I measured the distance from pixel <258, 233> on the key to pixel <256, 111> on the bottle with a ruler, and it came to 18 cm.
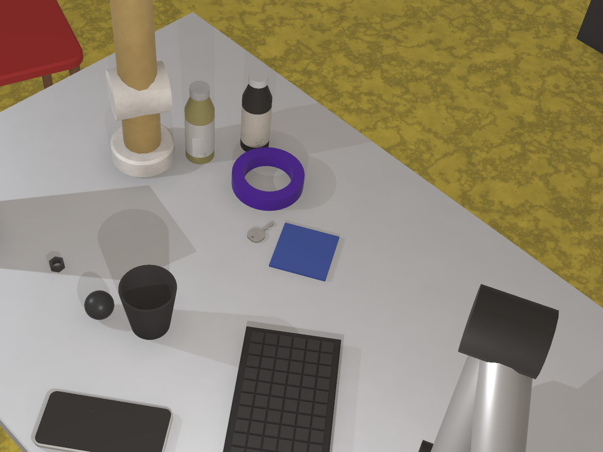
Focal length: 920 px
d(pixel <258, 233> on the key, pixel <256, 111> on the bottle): 18 cm
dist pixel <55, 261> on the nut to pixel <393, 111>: 164.6 cm
